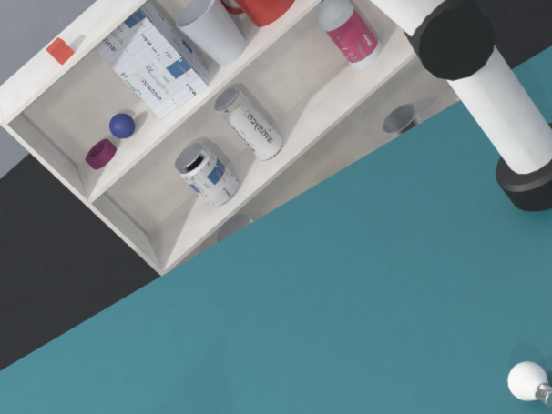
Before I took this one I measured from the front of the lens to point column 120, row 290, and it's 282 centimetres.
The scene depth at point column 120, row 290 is 282 centimetres.
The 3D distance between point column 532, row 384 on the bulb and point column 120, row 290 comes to 209.6 centimetres.
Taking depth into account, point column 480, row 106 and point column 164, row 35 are 95.6 centimetres apart.
